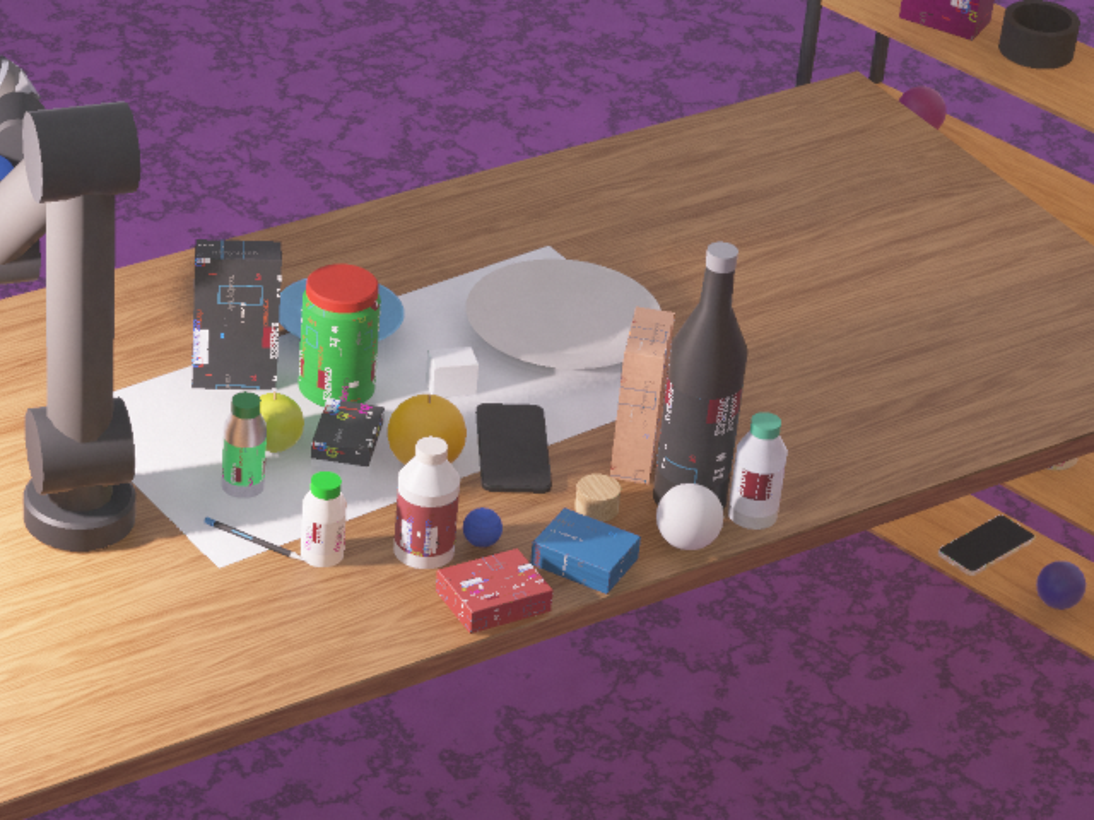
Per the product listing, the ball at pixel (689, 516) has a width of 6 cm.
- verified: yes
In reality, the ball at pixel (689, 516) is 6 cm wide.
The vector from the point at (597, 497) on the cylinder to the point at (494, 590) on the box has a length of 18 cm.
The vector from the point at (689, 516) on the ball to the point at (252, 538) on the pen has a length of 41 cm.
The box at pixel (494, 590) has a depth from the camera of 306 cm.
